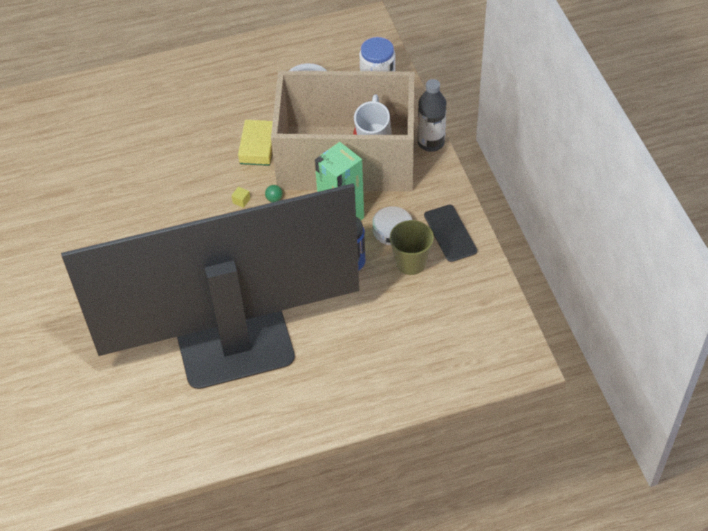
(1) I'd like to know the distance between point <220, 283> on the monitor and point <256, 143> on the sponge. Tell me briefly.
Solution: Around 0.59 metres.
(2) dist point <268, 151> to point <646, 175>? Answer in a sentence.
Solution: The distance is about 0.83 metres.
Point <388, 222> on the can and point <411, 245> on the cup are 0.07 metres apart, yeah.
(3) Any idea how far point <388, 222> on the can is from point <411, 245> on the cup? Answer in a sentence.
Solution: The answer is 0.07 metres.
